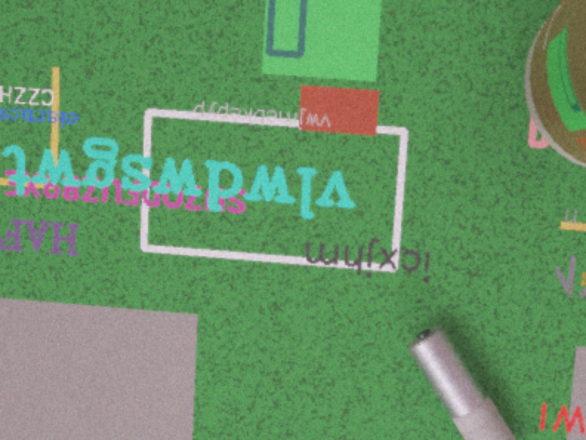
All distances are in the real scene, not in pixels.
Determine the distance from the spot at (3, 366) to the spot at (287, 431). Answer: Approximately 4in.
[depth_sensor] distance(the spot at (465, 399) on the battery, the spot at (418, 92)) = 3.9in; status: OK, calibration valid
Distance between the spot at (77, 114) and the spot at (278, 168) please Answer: Approximately 2.7in.
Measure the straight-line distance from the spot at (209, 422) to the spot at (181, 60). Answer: Approximately 4.8in.
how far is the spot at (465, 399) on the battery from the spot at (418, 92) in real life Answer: 3.9in.
